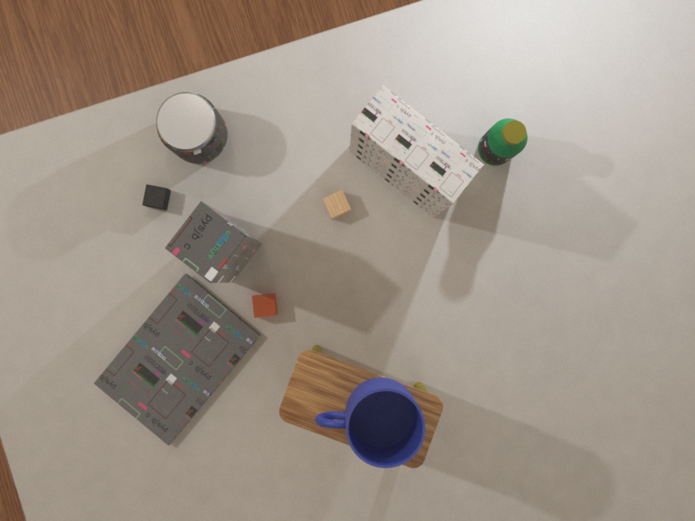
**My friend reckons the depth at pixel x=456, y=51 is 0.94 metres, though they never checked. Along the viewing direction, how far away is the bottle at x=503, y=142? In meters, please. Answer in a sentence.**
It's roughly 1.145 metres from the lens.

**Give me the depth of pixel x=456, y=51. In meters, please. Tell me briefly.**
Around 1.267 metres.

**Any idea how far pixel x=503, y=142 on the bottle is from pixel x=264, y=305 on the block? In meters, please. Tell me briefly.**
Around 0.396 metres.

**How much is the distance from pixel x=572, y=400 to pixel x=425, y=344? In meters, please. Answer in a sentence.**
That's roughly 0.227 metres.

